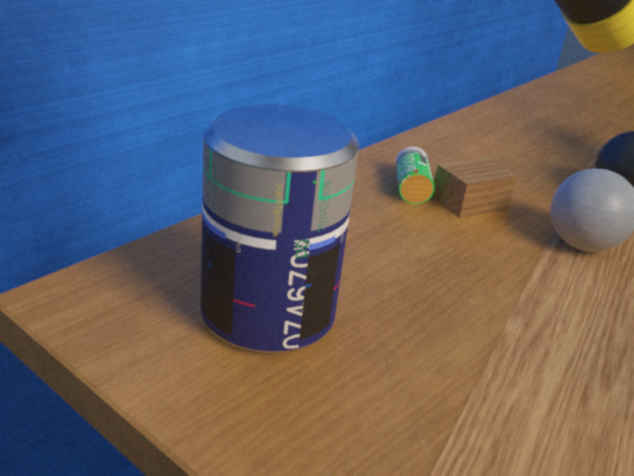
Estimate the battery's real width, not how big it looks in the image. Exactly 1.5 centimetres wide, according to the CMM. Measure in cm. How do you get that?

True size ≈ 1.5 cm (your figure)
There's nothing to calculate: the width is 1.5 cm.
